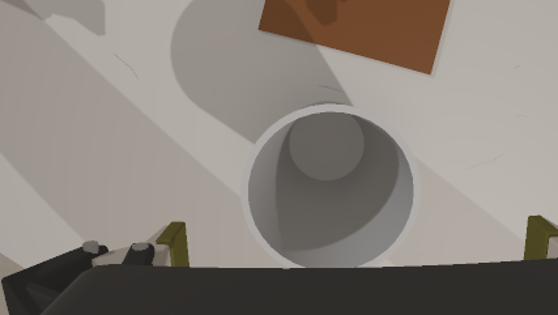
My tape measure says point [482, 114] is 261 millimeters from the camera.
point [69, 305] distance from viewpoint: 70 millimeters
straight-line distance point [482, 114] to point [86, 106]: 211 millimeters
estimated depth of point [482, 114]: 261 millimeters
